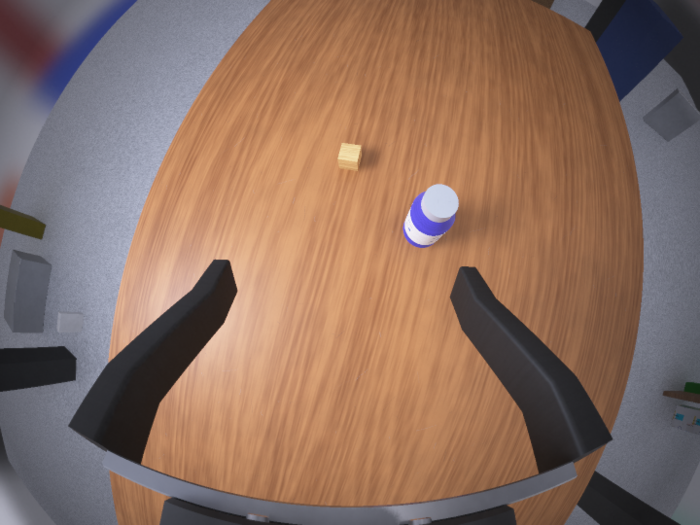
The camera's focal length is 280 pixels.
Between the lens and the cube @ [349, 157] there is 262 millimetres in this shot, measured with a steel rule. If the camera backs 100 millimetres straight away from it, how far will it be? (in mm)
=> 362 millimetres
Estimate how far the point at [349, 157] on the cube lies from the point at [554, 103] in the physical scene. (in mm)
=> Approx. 326 millimetres
